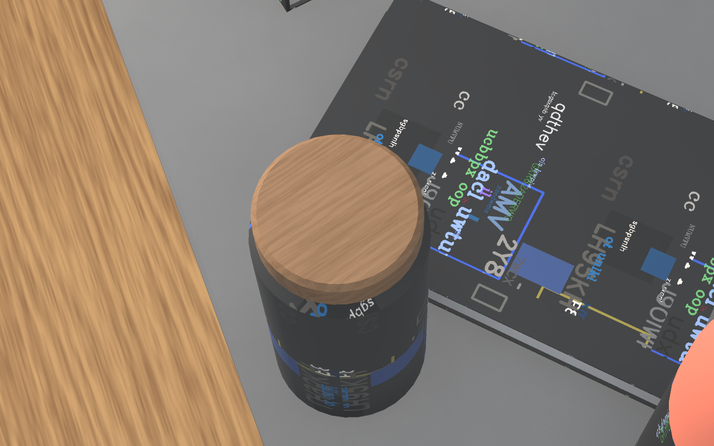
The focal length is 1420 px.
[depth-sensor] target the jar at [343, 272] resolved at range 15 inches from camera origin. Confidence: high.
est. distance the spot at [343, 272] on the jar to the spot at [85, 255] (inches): 40.7
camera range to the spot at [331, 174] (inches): 15.5
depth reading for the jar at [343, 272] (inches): 15
